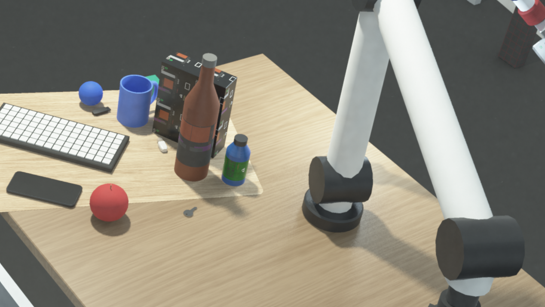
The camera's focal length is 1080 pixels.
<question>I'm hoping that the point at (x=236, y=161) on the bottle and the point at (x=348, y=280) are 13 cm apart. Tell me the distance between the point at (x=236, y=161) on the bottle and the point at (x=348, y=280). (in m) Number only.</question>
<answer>0.36</answer>
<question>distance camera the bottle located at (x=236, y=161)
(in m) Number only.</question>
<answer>2.35</answer>
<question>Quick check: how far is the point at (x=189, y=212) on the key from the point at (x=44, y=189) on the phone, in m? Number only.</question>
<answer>0.31</answer>
